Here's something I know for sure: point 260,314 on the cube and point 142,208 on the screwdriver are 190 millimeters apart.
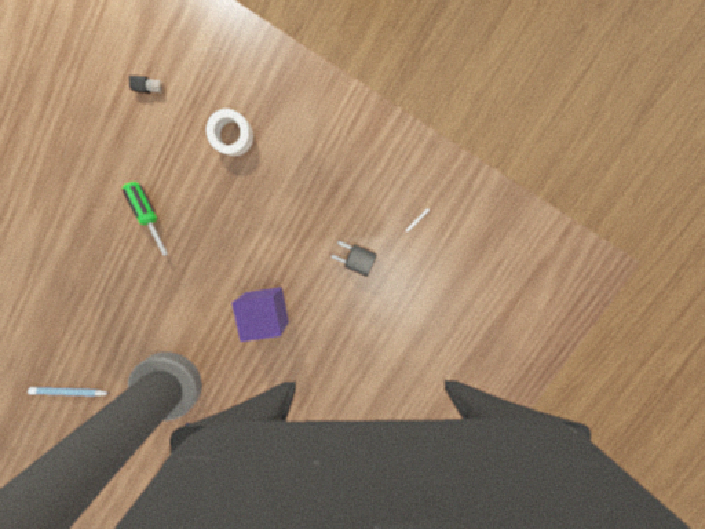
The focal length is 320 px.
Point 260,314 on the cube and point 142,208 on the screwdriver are 190 millimeters apart.
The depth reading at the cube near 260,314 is 369 millimeters.
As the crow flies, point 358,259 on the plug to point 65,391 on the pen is 434 millimeters.
